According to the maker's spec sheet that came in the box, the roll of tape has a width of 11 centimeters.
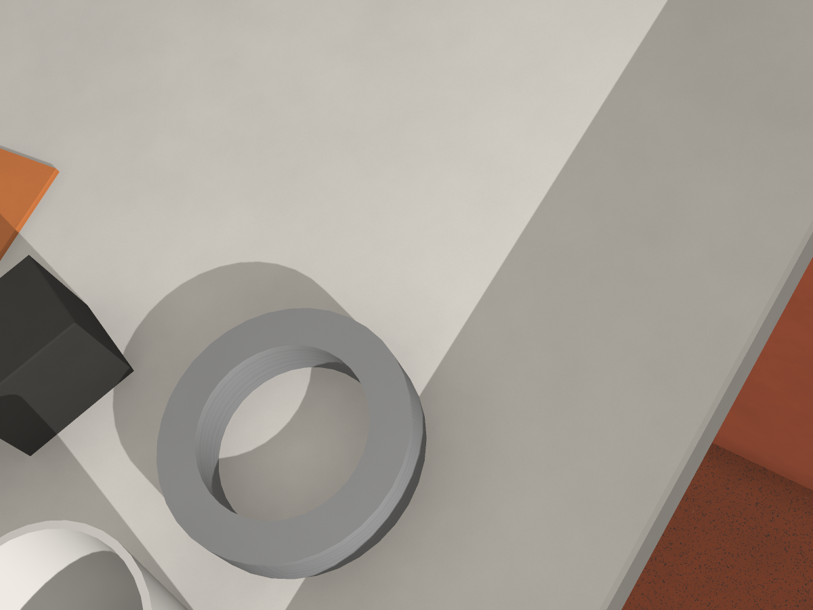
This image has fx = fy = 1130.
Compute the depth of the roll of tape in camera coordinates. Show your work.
Real span = 11.0 cm (as stated)
Edges: (196, 541), (388, 348)
Span in pixels = √((388 - 196)² + (541 - 348)²) = 272 px
Depth = focal length · real span / span in pixels = 1130 · 11.0 / 272 = 45.7 cm
